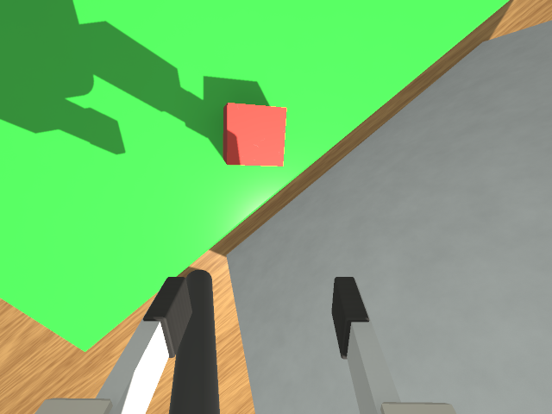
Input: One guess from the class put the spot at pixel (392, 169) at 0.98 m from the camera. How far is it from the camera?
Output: around 0.7 m
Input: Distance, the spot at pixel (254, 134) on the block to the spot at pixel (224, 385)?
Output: around 1.19 m
